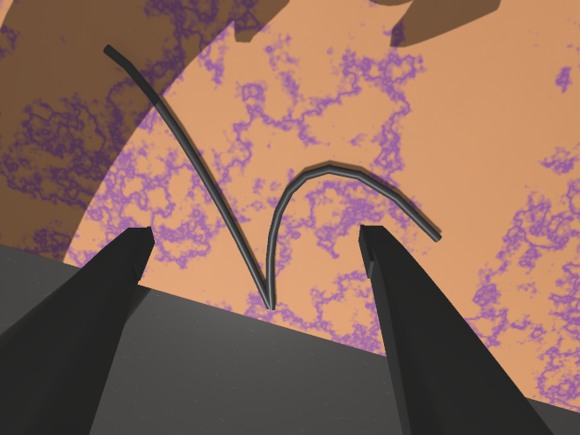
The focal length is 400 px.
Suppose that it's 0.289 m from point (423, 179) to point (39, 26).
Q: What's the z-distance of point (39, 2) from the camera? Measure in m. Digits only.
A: 0.264
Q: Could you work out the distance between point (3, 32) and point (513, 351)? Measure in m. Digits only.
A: 0.459
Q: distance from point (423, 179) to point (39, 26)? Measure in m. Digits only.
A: 0.289
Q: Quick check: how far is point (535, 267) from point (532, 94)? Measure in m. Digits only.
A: 0.132
